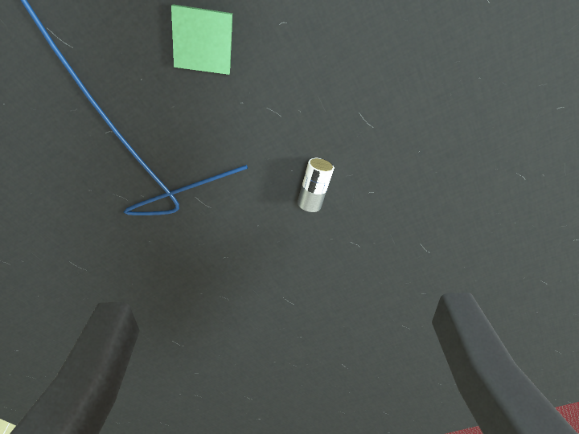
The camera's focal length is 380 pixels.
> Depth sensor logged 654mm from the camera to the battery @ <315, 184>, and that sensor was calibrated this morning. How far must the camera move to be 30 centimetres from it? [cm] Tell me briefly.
It works out to 35.4 centimetres.
